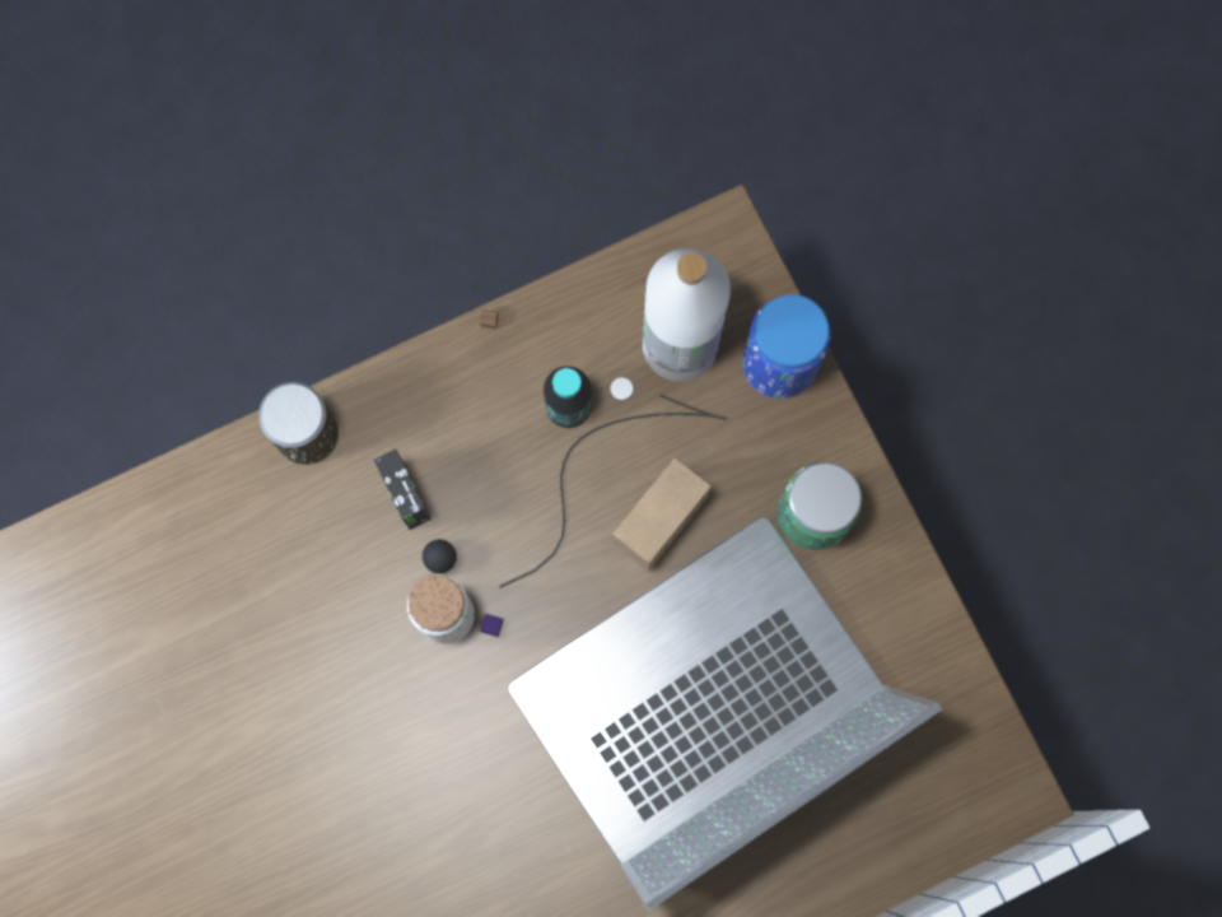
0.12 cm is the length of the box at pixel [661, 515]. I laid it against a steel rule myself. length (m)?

I think there's been a mix-up: it looks like 0.12 m, not 0.12 cm.

